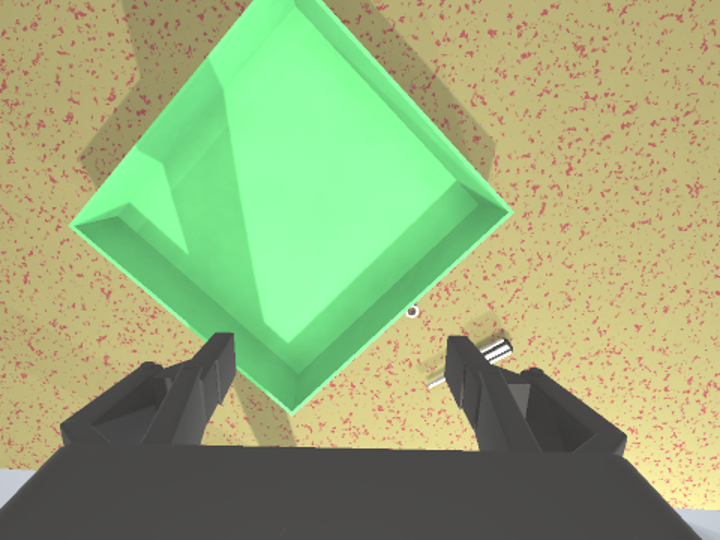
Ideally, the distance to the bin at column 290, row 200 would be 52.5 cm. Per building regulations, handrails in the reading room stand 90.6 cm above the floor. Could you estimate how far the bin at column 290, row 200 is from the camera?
In camera coordinates, the bin at column 290, row 200 has a depth of 47.2 cm.
